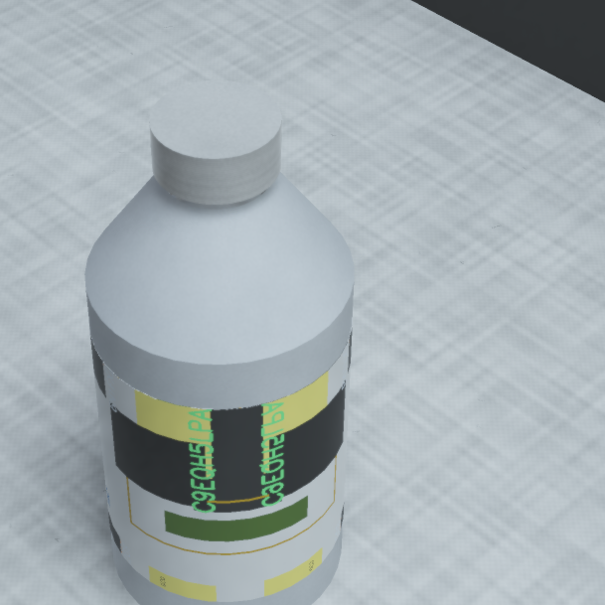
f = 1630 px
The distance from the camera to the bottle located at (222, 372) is 37.7 centimeters.
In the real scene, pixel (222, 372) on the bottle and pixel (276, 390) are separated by 1.6 centimeters, point to point.
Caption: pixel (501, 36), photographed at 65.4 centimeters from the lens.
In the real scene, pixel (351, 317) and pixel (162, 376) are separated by 5.1 centimeters, point to point.
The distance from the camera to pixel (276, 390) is 38.6 centimeters.
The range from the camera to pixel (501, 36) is 65.4 centimeters.
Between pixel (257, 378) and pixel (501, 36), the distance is 31.3 centimeters.
